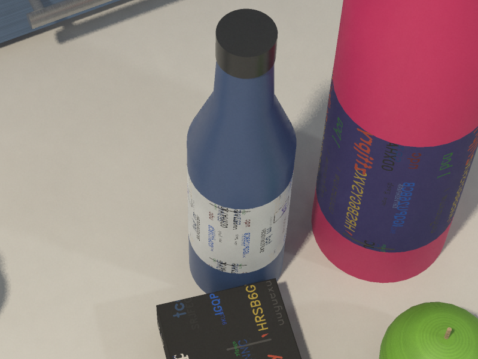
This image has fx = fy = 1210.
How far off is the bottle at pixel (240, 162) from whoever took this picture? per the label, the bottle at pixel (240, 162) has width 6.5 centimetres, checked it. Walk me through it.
True span = 6.5 cm (your figure)
Opposite edges: (186, 151), (295, 151)
Span in pixels = 295 - 186 = 109 px
Depth = focal length · true span / span in pixels = 1210 · 6.5 / 109 = 72.2 cm
